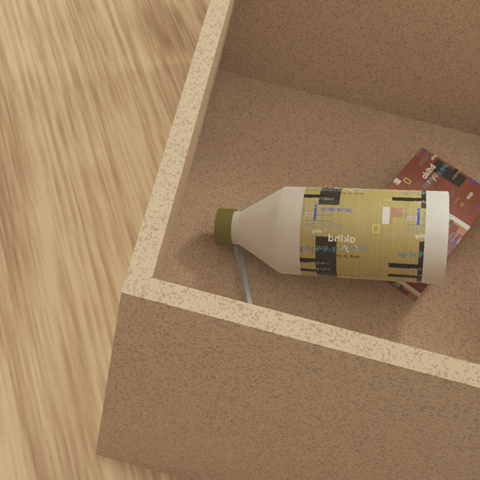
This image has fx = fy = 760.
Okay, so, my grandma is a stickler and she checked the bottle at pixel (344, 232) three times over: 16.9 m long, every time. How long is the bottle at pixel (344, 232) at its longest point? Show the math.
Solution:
16.9 m can't be right, so I'll go by the picture.
Depth ~ 55.7 cm
Opposite edges: (214, 226), (447, 237)
Size in the image = sqrt((447 - 214)**2 + (237 - 226)**2) = 233 px
Real size = depth * size in the image / focal length = 55.7 * 233 / 760 = 17.1 cm
